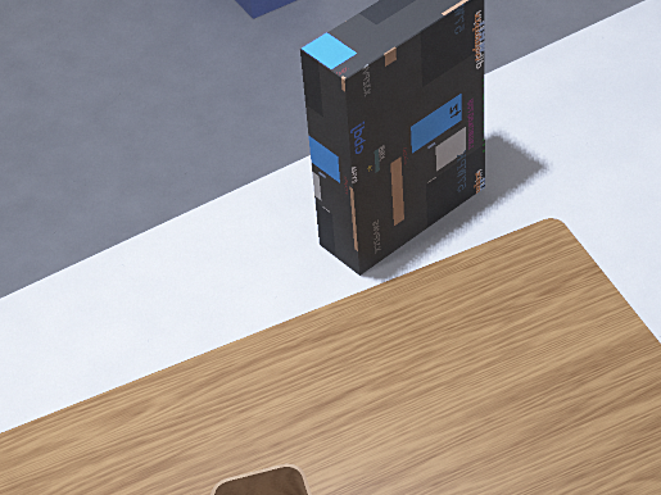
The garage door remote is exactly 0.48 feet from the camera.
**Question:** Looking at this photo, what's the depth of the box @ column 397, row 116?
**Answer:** ~5.1 feet

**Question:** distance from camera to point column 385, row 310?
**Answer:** ~5.3 feet

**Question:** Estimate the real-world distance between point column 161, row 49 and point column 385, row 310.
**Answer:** ~5.8 feet

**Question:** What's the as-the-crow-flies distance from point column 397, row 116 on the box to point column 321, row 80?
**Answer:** ~0.3 feet

